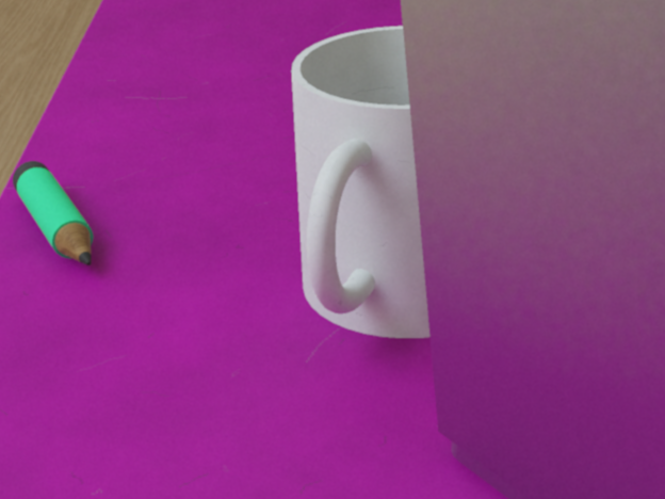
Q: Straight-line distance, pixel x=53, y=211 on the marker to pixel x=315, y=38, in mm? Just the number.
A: 276
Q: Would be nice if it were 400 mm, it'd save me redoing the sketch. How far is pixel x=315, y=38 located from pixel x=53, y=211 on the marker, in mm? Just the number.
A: 276
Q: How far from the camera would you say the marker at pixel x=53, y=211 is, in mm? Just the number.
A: 585
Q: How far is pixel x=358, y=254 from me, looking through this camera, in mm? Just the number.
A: 506
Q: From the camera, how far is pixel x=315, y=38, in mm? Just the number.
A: 814
